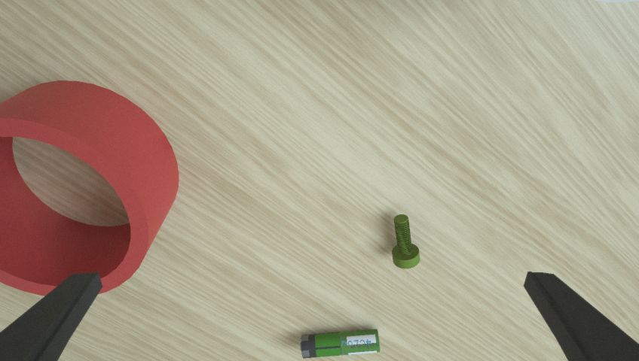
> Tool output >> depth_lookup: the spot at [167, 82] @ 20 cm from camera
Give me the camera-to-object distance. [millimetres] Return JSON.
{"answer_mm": 200}
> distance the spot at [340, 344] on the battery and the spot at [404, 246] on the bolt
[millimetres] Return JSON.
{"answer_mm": 82}
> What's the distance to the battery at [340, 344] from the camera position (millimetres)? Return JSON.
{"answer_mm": 270}
